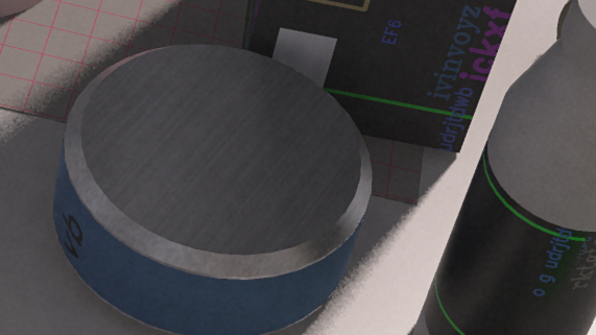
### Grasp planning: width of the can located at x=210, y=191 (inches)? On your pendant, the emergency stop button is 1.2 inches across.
3.2 inches

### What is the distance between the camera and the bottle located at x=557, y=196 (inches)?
18.1 inches

